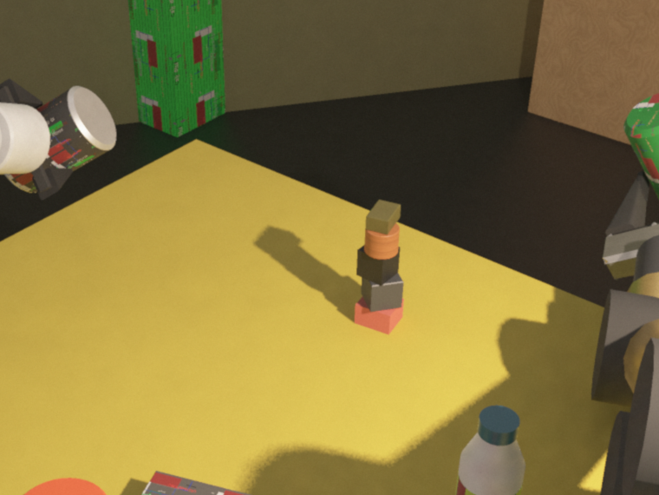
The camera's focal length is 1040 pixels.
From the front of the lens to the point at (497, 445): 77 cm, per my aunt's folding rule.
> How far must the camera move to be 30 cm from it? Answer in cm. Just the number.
47
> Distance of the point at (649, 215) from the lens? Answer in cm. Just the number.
283
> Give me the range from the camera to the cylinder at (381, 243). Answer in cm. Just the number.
103
